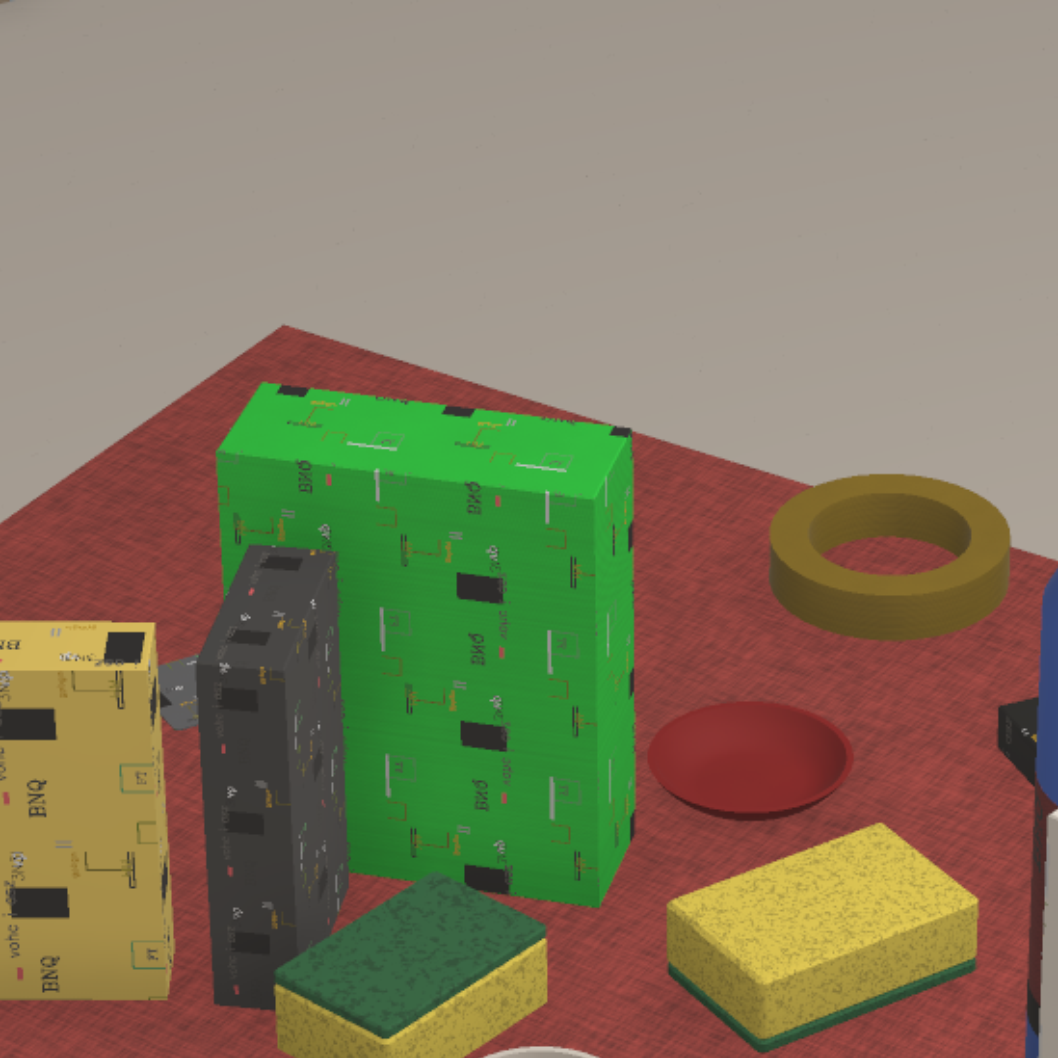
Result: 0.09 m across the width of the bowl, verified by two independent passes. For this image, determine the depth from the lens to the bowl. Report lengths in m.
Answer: 2.53
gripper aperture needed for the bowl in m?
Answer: 0.09
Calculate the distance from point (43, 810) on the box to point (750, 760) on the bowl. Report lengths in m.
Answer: 0.35
